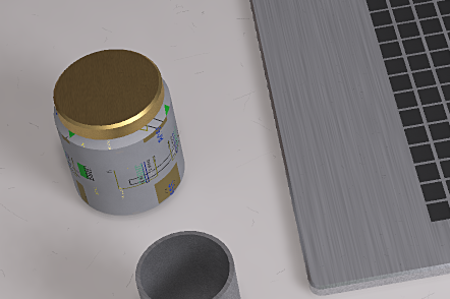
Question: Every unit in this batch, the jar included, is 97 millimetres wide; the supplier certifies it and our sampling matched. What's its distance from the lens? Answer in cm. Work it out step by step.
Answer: True span = 9.7 cm (your figure)
Opposite edges: (62, 146), (174, 118)
Apparent span = sqrt((174 - 62)^2 + (146 - 118)^2) = 115 px
Focal length: about 1340 px
Depth = focal length * true span / apparent span = 1340 * 9.7 / 115 = 113.0 cm
